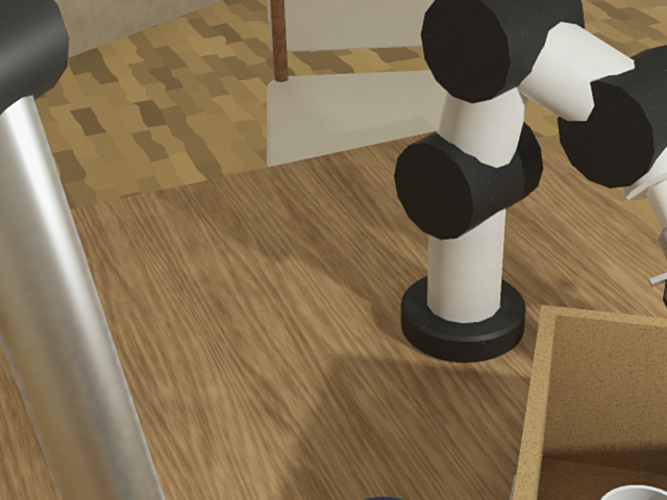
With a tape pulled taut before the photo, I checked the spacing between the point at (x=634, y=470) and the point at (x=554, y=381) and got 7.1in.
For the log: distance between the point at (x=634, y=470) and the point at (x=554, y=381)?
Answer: 7.1in
